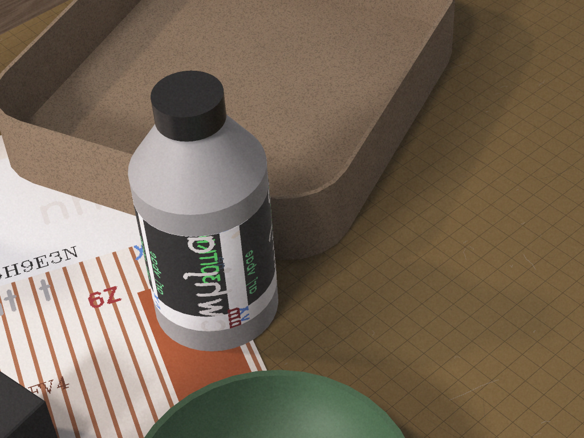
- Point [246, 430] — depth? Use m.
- approximately 0.504m
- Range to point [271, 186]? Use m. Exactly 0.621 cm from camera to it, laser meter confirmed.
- 0.621 cm can't be right. It looks like about 0.621m.
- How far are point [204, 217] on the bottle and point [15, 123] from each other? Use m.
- approximately 0.169m
